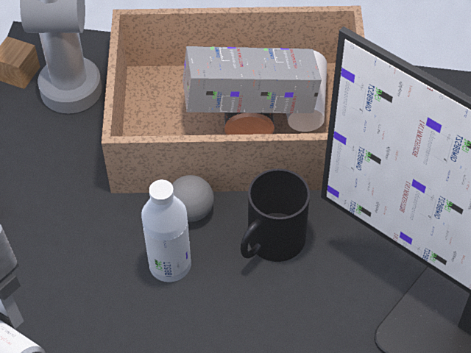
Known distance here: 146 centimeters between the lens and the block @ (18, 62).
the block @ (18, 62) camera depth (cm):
146
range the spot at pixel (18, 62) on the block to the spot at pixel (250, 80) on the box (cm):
38
